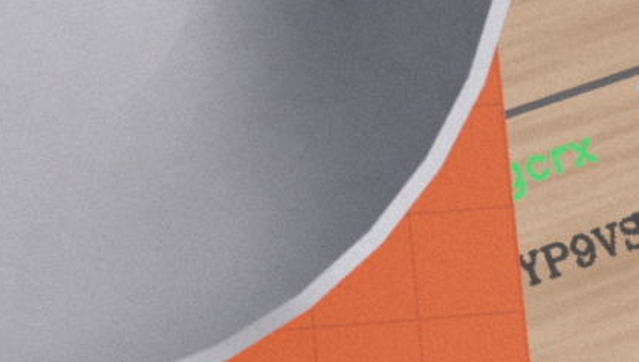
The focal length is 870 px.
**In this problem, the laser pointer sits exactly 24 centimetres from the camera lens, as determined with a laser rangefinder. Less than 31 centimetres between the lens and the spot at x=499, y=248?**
Yes.

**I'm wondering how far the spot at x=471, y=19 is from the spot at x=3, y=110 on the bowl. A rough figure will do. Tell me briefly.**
Approximately 10 centimetres.

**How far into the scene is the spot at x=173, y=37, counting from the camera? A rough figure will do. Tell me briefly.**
It's roughly 20 centimetres from the lens.

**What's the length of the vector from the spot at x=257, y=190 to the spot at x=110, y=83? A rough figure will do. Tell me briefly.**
Around 4 centimetres.

